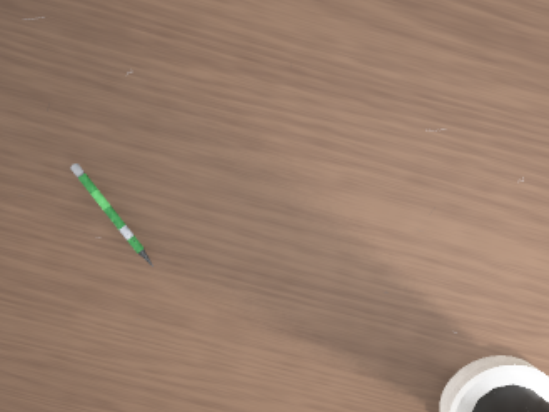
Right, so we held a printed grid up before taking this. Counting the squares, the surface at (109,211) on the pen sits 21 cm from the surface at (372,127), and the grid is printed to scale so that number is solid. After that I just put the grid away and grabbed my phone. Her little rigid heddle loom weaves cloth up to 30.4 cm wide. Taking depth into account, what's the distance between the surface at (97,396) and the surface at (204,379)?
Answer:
9.8 cm
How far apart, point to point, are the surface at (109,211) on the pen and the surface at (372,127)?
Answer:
21 cm
